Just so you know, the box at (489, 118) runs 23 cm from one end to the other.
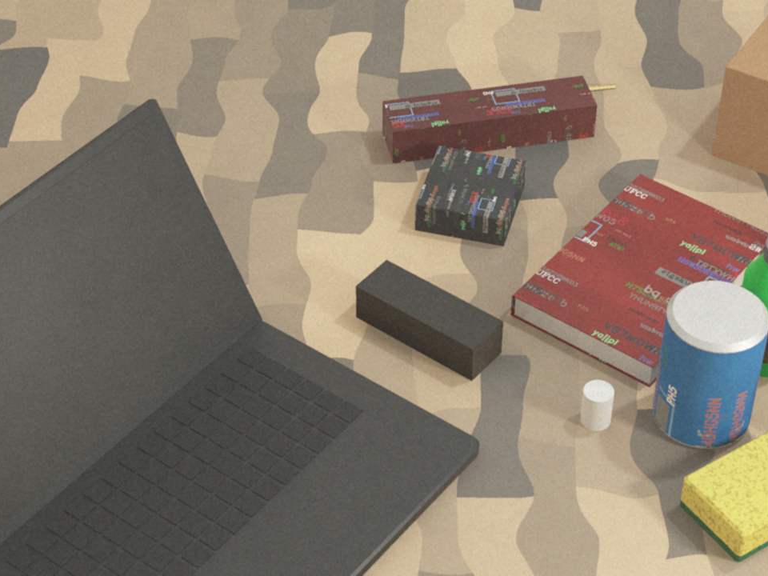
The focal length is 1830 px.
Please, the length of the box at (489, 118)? 23 cm
